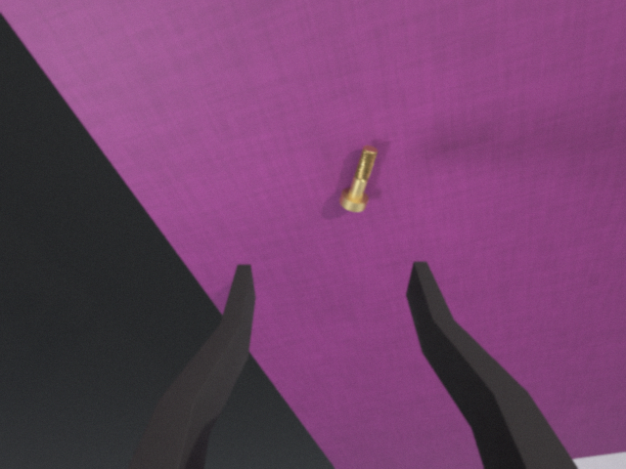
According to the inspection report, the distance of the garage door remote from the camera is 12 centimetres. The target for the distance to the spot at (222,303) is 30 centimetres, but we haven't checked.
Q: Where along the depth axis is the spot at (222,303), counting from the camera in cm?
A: Maybe 33.7 centimetres.
